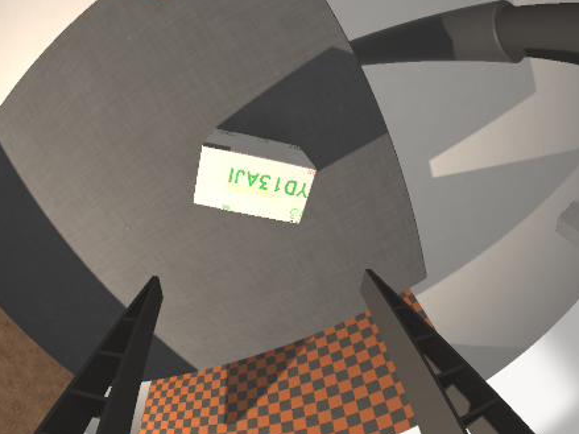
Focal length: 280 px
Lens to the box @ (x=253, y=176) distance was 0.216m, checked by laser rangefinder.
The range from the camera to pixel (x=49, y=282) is 0.333m.
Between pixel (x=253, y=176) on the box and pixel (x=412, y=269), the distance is 0.314m.
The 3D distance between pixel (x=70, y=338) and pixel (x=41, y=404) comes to 0.211m.
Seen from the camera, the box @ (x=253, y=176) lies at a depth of 0.216m.
